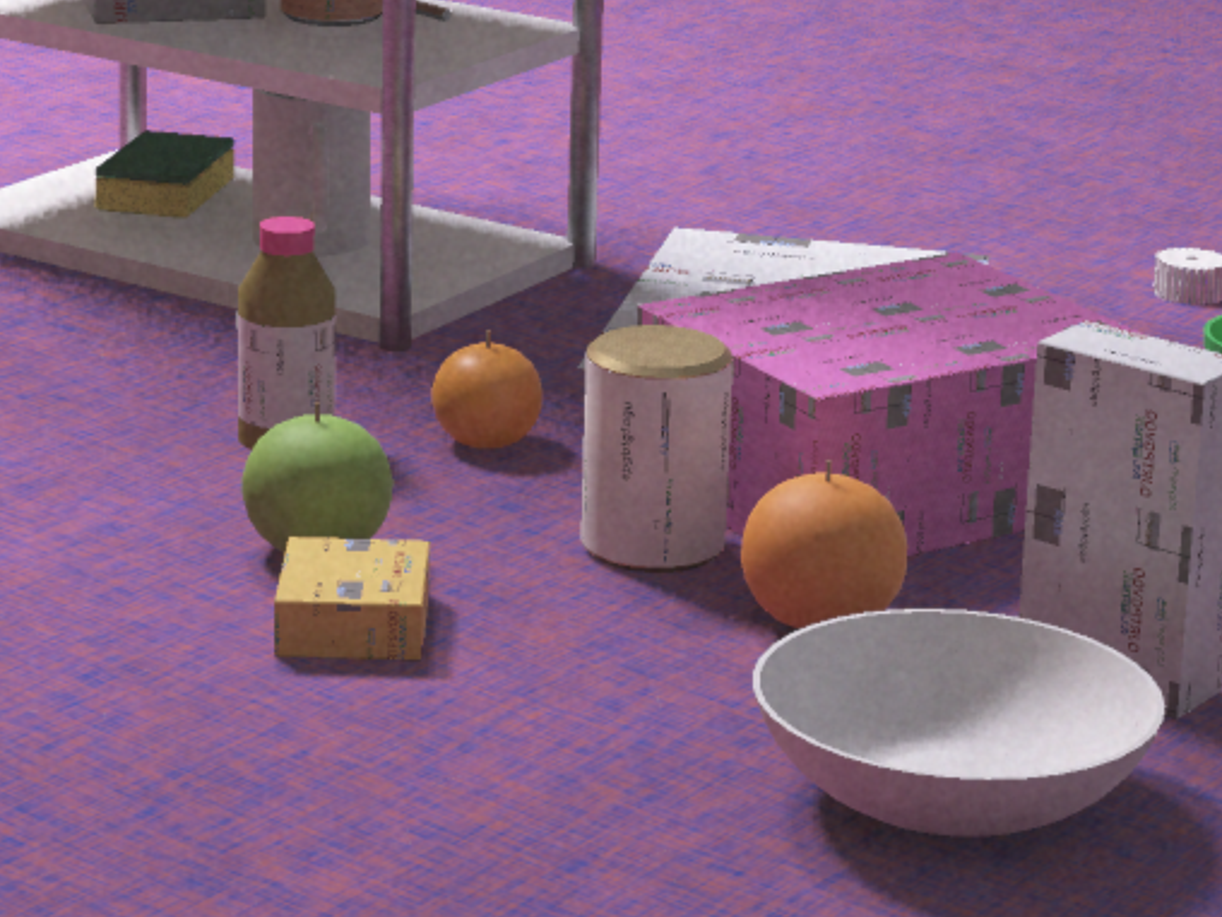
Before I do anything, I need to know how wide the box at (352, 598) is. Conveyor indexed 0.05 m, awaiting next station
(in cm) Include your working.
Distance ~ 169.8 cm
Endpoints: (277, 596), (427, 600)
Size in pixels = sqrt((427 - 277)**2 + (600 - 596)**2) = 150 px
Focal length ~ 3580 px
True size = distance * size in pixels / focal length = 169.8 * 150 / 3580 = 7.1 cm
